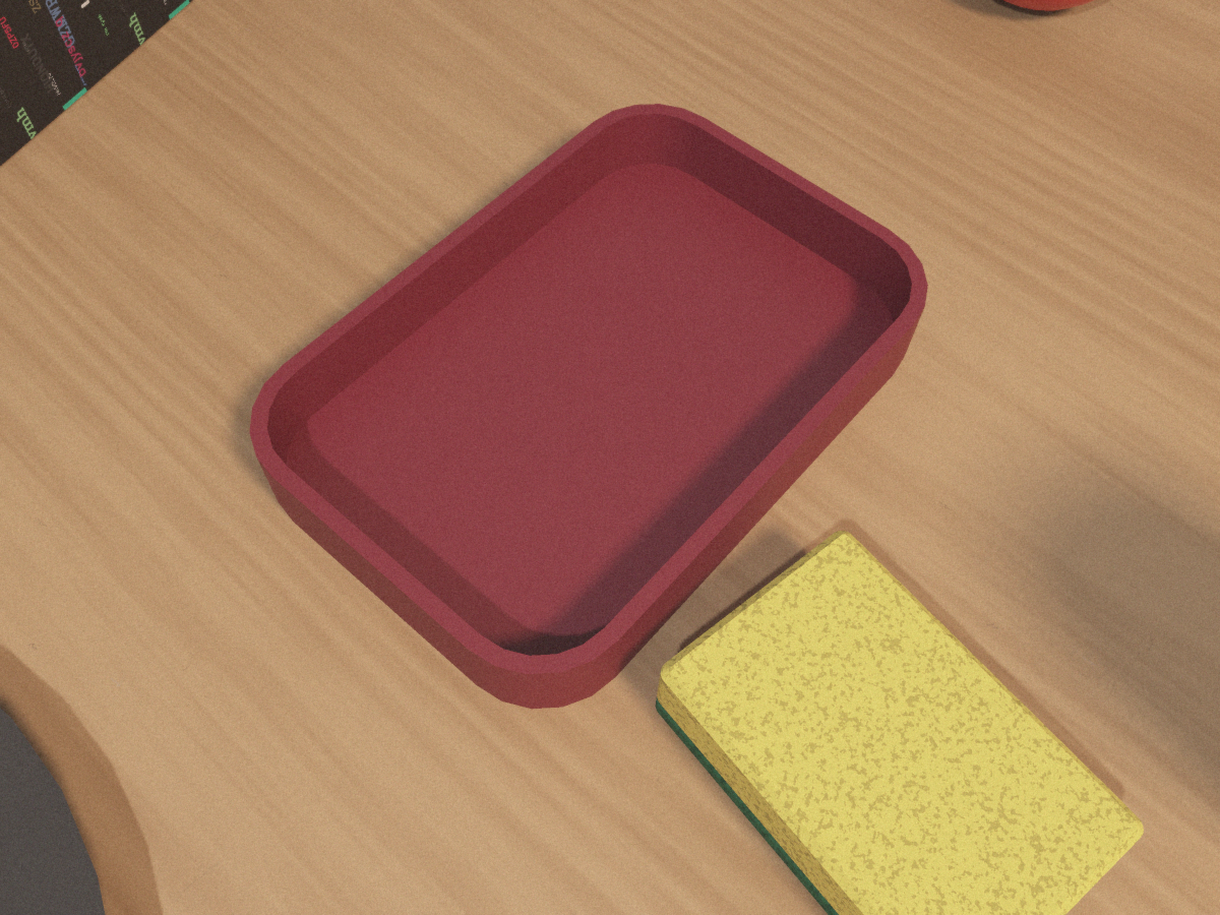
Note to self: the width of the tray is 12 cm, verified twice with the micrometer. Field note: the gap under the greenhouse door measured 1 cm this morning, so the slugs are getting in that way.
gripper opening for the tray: 12 cm
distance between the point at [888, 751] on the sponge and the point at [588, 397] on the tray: 13 cm
